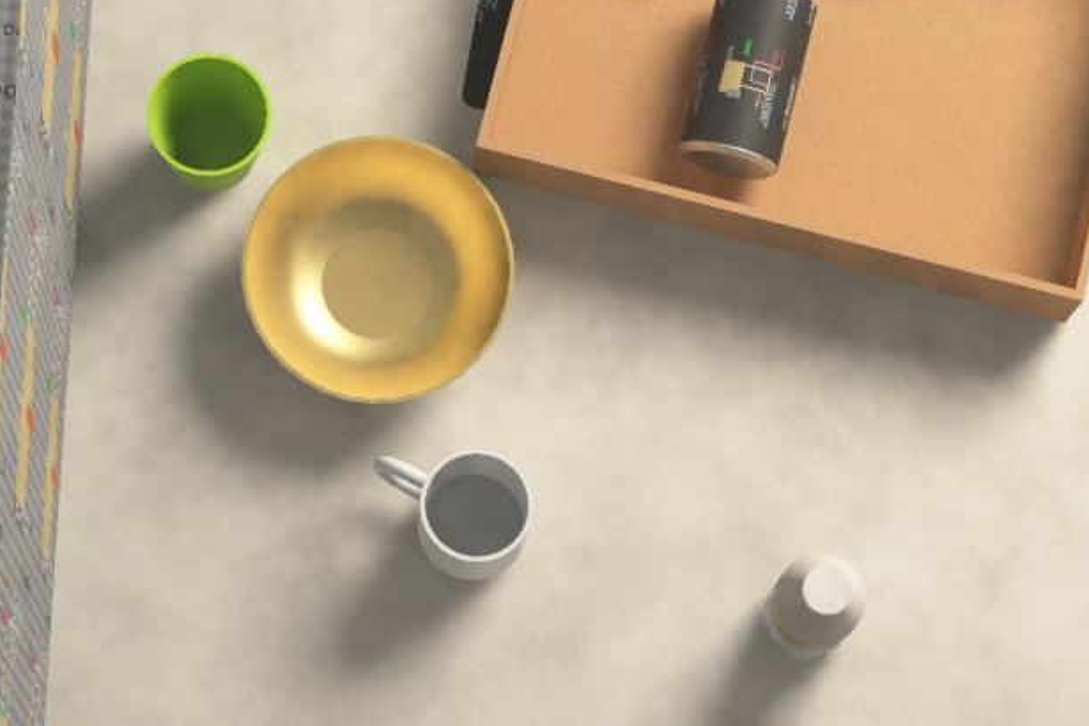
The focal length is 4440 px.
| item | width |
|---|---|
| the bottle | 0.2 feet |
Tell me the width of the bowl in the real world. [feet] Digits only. 0.6
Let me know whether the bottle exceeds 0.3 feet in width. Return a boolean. False
